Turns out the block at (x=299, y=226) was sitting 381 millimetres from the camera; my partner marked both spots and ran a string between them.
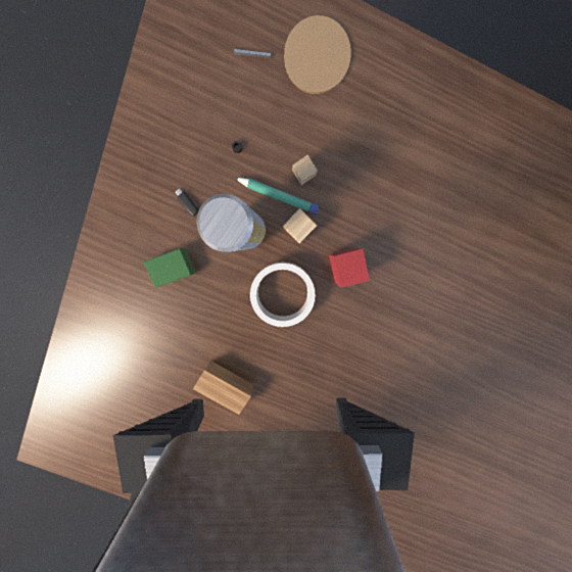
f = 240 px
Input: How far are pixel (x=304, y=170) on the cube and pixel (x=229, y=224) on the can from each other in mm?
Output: about 182 millimetres
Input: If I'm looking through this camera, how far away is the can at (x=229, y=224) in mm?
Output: about 264 millimetres
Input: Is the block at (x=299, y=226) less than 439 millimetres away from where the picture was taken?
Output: yes
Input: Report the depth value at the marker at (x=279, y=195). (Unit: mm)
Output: about 395 millimetres
